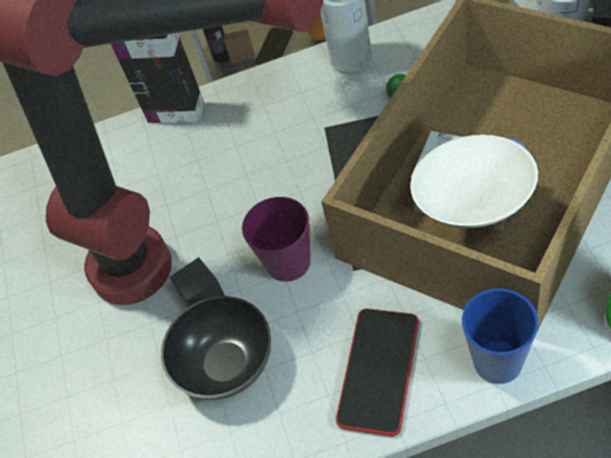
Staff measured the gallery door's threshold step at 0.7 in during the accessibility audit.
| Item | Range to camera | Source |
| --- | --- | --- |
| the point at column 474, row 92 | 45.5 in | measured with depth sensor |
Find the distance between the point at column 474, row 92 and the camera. 45.5 in
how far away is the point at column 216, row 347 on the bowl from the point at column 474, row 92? 20 in
